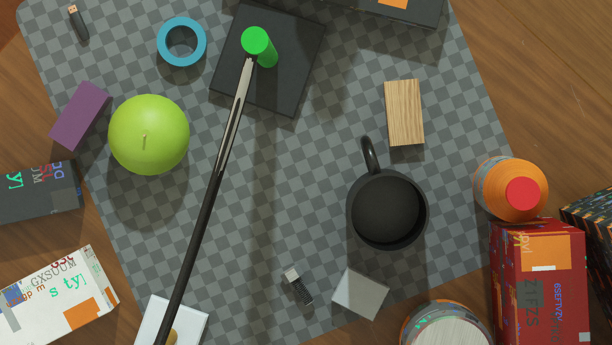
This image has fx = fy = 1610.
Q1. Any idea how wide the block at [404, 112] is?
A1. 3 centimetres

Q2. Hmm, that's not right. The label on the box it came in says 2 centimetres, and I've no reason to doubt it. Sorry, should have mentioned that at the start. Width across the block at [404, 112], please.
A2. 2 centimetres

